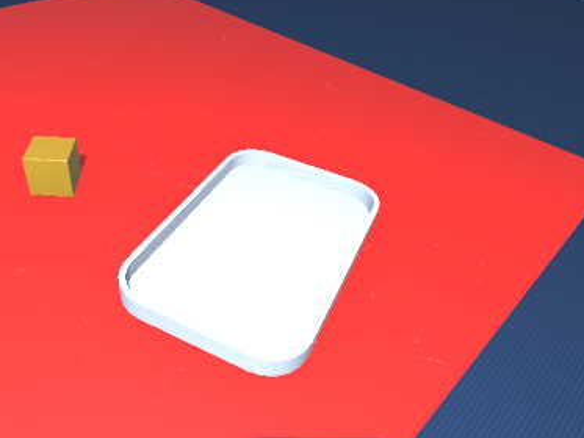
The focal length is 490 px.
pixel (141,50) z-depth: 61.1 cm
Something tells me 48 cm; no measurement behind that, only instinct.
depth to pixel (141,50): 61.1 cm
